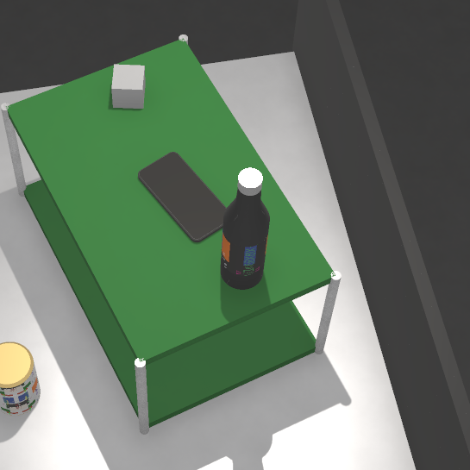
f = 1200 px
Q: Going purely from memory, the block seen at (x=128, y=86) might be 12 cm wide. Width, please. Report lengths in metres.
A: Width-wise, the block seen at (x=128, y=86) comes in at 0.05 m.
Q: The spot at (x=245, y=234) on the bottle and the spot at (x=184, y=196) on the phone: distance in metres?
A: A string stretched from the spot at (x=245, y=234) on the bottle to the spot at (x=184, y=196) on the phone would measure 0.21 m.
